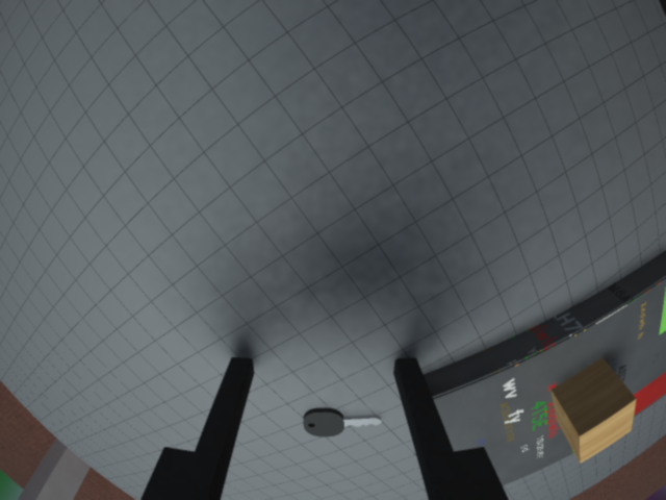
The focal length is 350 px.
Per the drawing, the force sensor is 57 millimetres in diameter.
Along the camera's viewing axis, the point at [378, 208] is 135 millimetres out.
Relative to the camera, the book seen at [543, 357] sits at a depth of 142 millimetres.
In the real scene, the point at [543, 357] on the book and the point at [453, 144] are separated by 111 millimetres, point to point.
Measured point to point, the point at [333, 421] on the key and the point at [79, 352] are 164 millimetres apart.
